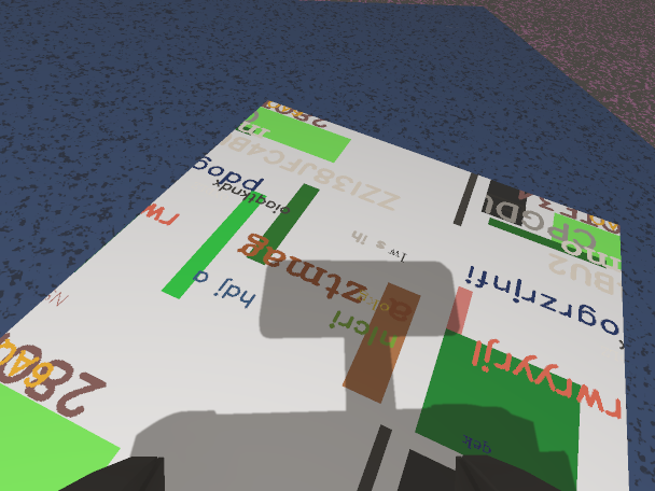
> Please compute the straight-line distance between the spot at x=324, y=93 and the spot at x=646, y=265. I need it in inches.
Taking depth into account, the spot at x=324, y=93 and the spot at x=646, y=265 are 8.1 inches apart.
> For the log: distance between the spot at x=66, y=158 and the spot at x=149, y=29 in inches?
Measured in 3D, the distance from the spot at x=66, y=158 to the spot at x=149, y=29 is 5.9 inches.
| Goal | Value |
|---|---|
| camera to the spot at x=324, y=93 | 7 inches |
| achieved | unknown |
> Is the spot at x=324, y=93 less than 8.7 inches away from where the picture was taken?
no
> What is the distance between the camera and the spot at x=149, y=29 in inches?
In camera coordinates, the spot at x=149, y=29 has a depth of 13.1 inches.
